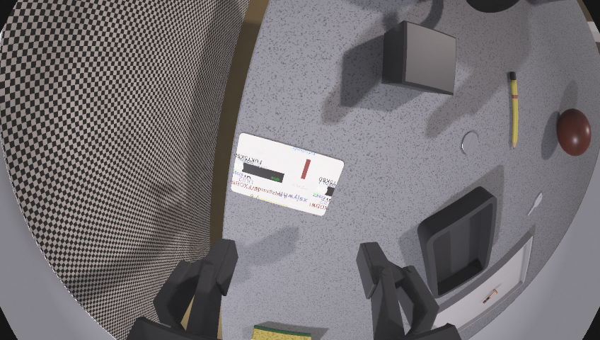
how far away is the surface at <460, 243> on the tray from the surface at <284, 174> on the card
23 cm.
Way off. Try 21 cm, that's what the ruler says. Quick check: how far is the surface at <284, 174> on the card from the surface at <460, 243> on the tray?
21 cm.
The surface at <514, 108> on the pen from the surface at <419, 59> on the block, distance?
14.3 cm.
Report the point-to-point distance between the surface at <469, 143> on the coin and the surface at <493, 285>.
33.8 cm.
